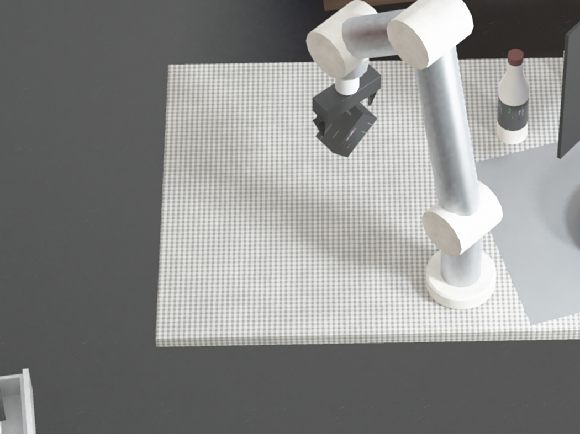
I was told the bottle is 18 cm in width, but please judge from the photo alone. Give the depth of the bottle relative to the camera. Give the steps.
Physical size ≈ 5.9 cm
Edge pixels: (498, 95), (528, 97)
Size in pixels = √((528 − 498)² + (97 − 95)²) = 30 px
Focal length ≈ 2610 px
Distance = focal length × physical size / size in pixels = 2610 × 5.9 / 30 = 513.3 cm
